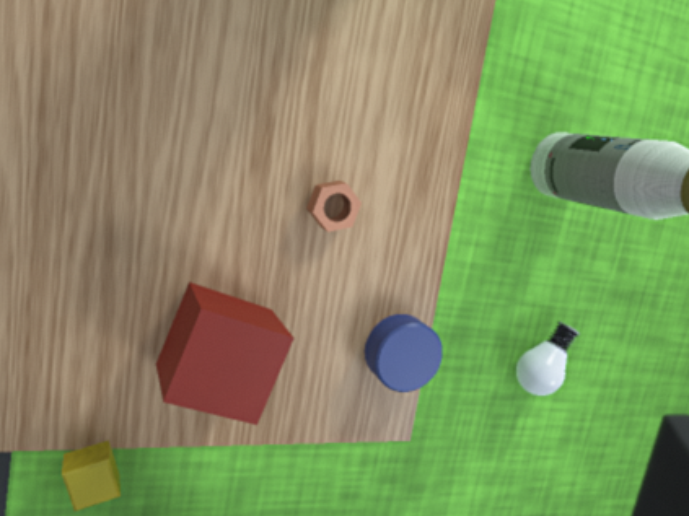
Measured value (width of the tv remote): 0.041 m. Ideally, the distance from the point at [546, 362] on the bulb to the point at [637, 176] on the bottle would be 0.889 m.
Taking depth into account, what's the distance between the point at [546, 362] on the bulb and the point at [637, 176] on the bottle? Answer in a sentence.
Between the point at [546, 362] on the bulb and the point at [637, 176] on the bottle, the distance is 0.148 m.
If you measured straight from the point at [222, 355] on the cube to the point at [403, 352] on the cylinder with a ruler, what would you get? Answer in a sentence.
Between the point at [222, 355] on the cube and the point at [403, 352] on the cylinder, the distance is 0.12 m.
